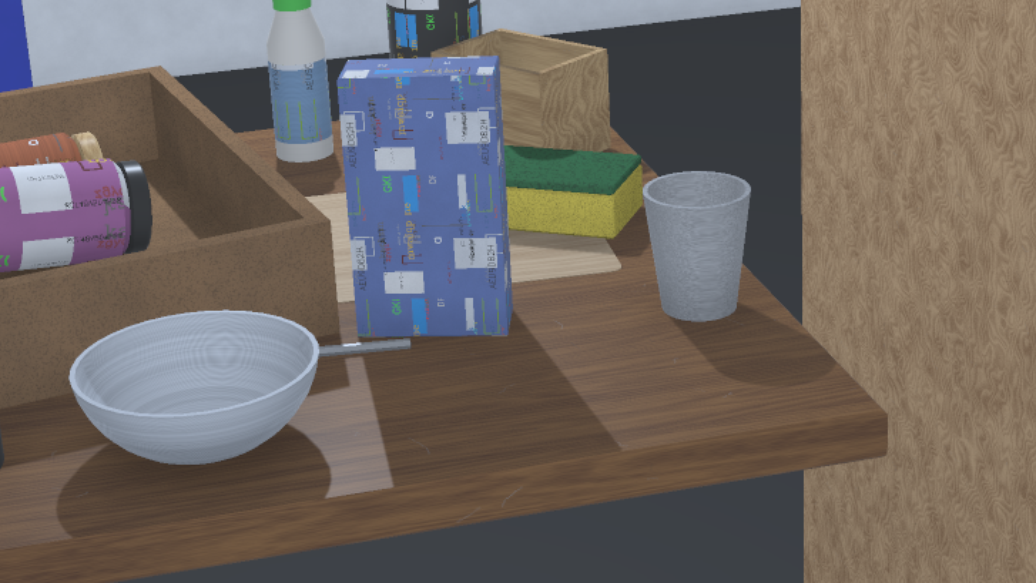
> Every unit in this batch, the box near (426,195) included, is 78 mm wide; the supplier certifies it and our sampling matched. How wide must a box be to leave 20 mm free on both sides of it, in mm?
It works out to 118 mm.
